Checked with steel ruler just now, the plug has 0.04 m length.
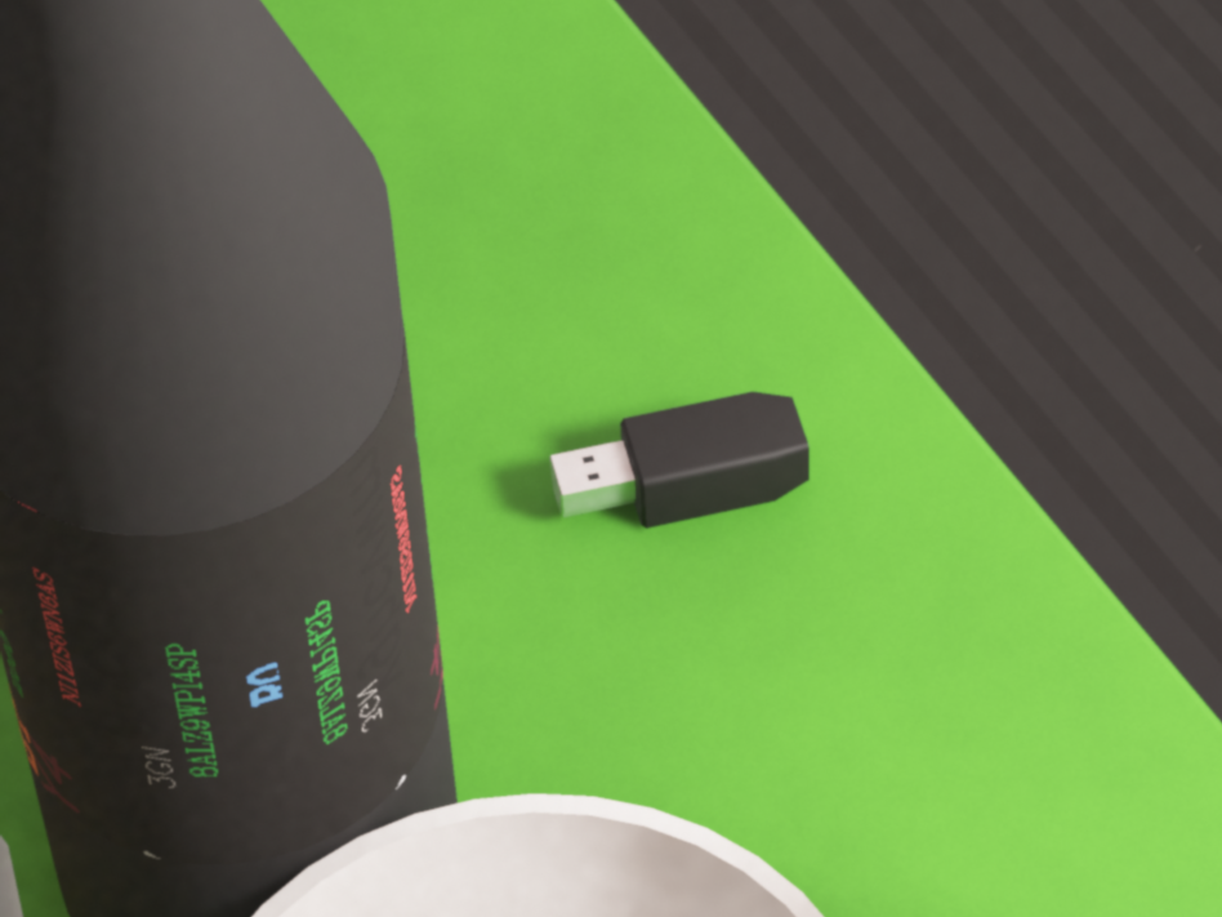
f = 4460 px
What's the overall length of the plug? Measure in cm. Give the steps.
Physical span = 4.0 cm, as given
No estimate is needed, so the answer is 4.0 cm.
